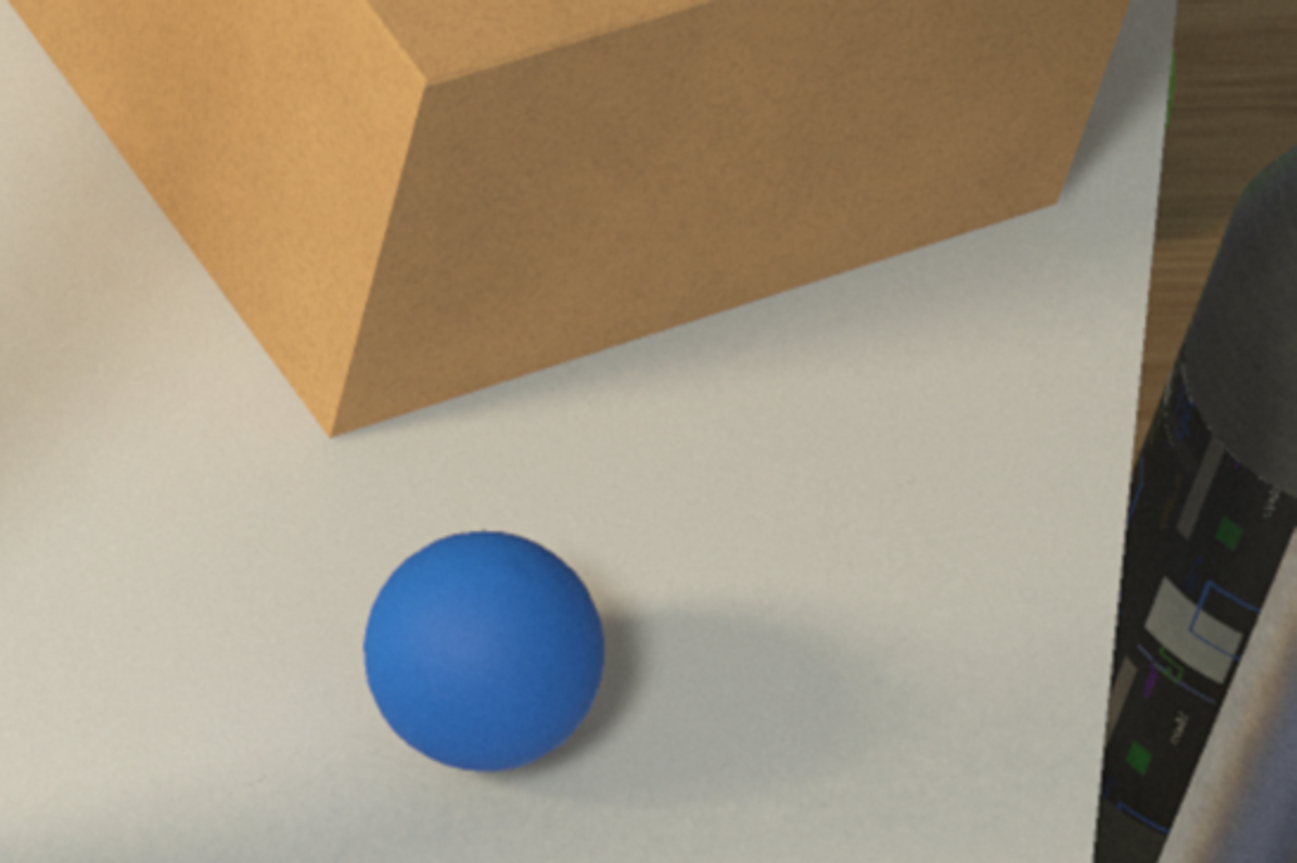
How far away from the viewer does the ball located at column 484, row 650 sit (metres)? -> roughly 1.27 m
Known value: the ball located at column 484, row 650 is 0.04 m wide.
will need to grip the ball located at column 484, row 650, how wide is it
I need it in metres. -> 0.04 m
